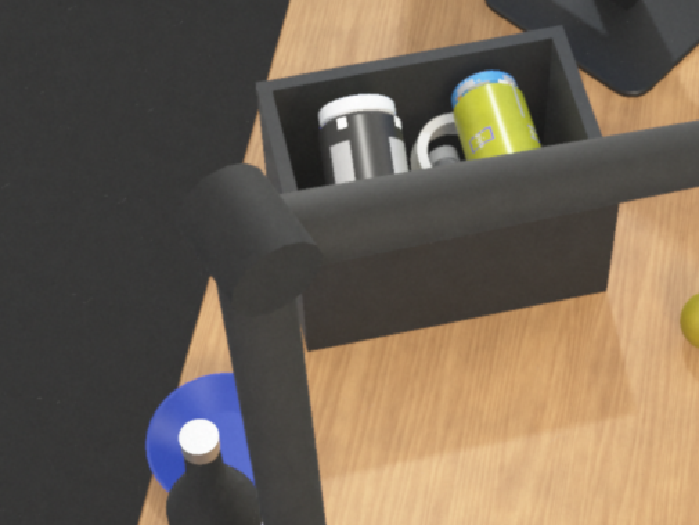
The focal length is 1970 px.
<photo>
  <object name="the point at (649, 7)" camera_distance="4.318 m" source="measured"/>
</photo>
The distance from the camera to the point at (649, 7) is 4.318 m.
